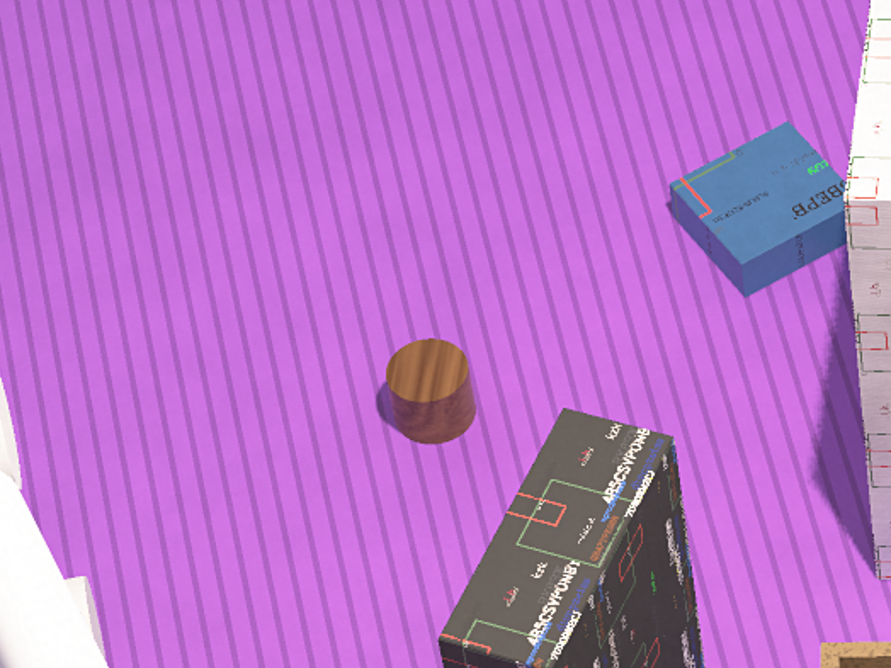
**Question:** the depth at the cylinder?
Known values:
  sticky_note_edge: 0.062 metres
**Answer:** roughly 2.63 metres

